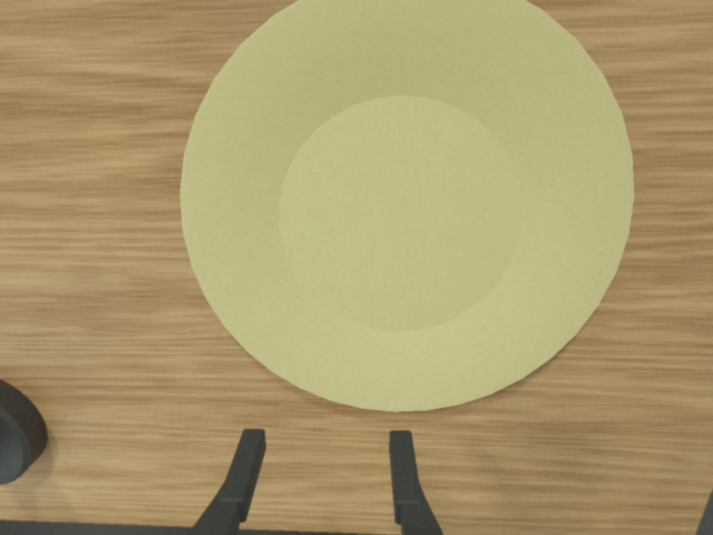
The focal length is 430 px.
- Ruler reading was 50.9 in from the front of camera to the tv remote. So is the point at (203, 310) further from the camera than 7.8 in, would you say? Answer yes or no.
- Yes.
